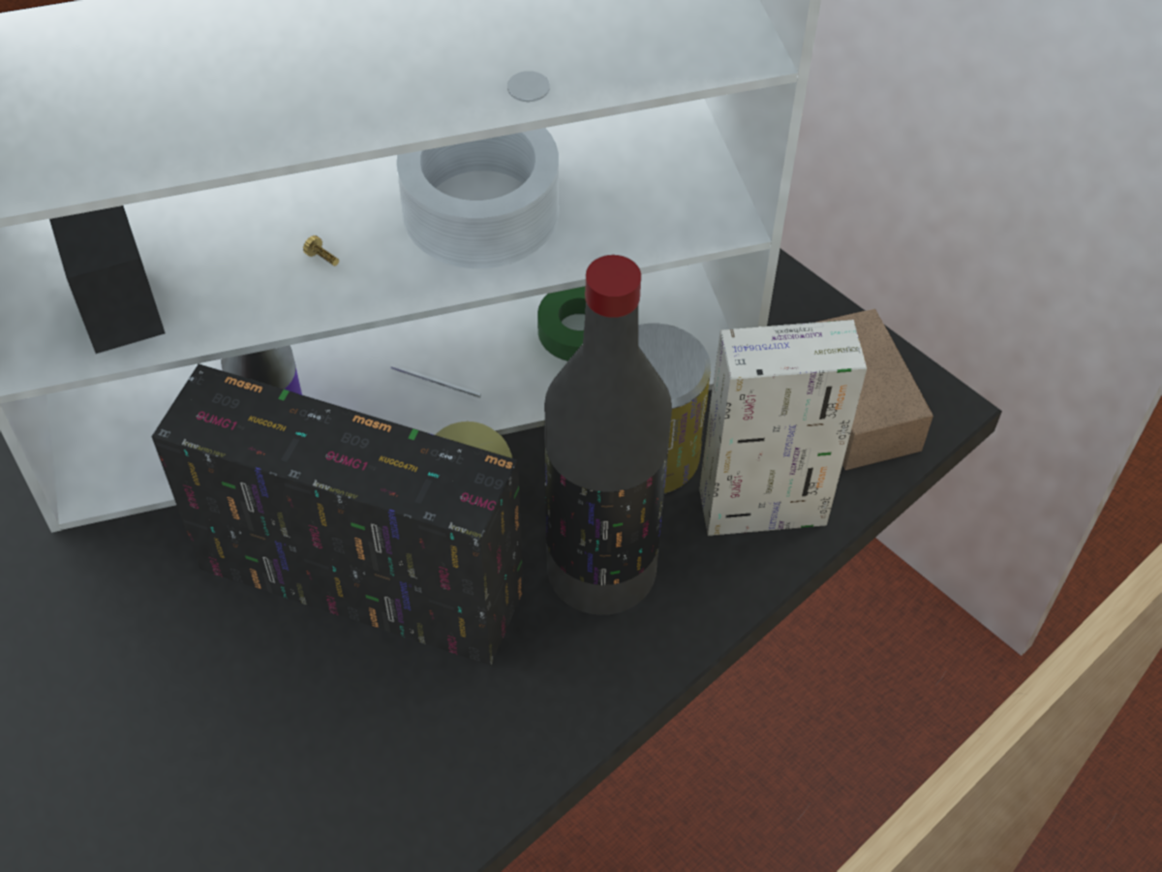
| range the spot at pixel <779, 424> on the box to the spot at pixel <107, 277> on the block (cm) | 42 |
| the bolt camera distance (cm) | 102 |
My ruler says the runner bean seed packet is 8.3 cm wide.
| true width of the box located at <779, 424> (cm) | 9 |
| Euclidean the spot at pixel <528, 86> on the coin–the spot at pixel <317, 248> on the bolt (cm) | 20 |
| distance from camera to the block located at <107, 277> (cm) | 93 |
